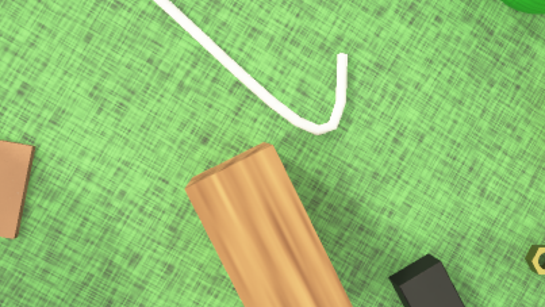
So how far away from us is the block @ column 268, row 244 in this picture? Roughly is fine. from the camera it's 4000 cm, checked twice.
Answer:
I think there's been a mix-up: it looks like 25 cm, not 4000 cm.
